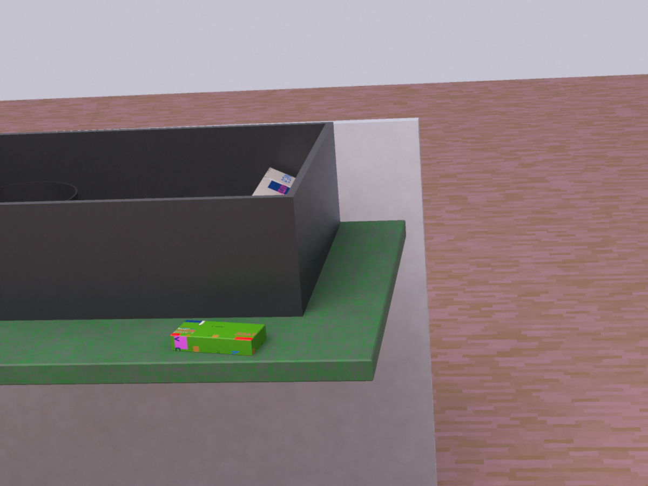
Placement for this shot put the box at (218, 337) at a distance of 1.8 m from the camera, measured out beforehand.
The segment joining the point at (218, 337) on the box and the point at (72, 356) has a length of 0.2 m.
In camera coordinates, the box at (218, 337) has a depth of 1.8 m.
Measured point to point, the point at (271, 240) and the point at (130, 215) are 0.2 m apart.
